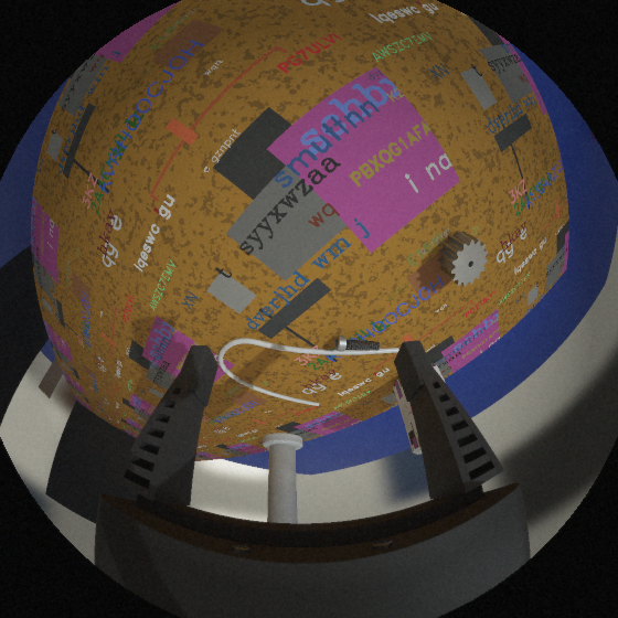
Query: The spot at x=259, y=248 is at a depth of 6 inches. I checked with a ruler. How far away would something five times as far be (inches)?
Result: That would be 30 inches.
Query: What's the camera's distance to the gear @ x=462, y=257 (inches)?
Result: The camera is 5 inches from the gear @ x=462, y=257.
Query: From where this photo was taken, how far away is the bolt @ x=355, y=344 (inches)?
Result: The depth is 8 inches.
